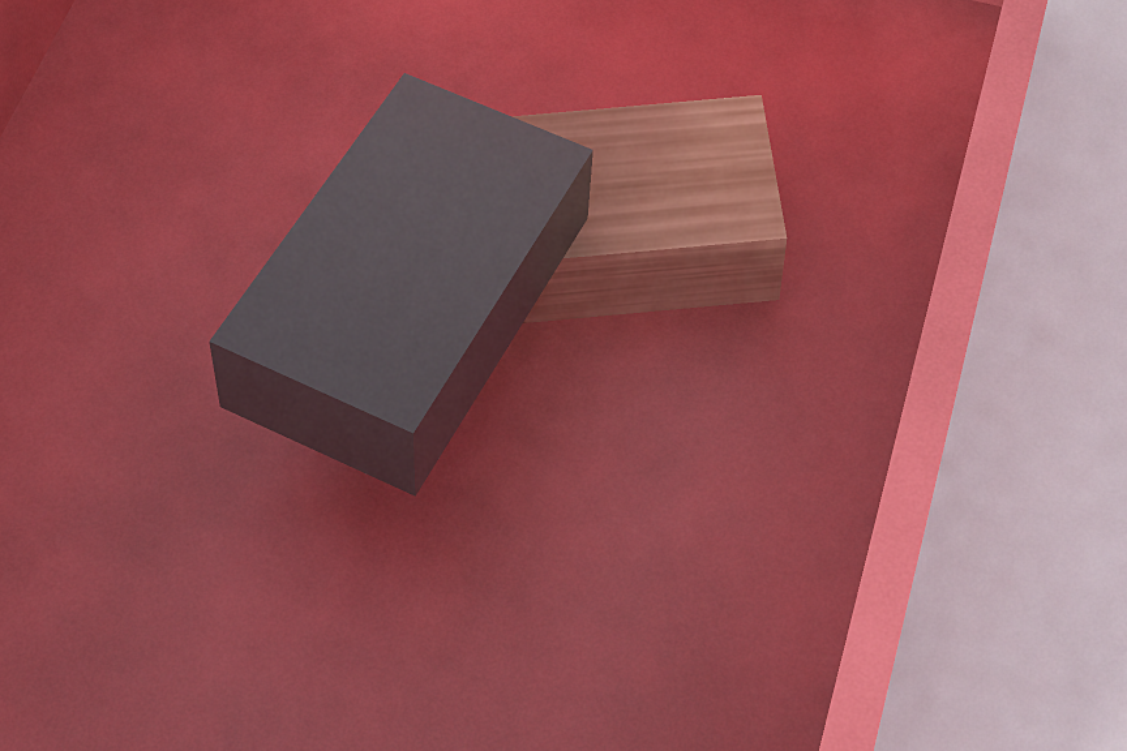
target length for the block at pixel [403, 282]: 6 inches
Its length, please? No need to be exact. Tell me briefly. I make the block at pixel [403, 282] about 4 inches.
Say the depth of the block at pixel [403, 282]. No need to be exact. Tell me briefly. Roughly 21 inches from the viewpoint.
